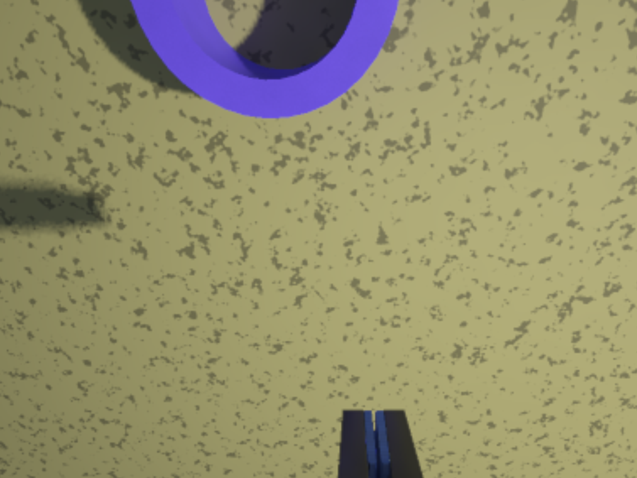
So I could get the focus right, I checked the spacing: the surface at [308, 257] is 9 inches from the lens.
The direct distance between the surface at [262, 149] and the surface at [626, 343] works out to 9 inches.
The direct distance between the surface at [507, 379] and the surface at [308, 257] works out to 6 inches.
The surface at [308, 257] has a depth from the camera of 9 inches.
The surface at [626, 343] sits 10 inches from the camera.
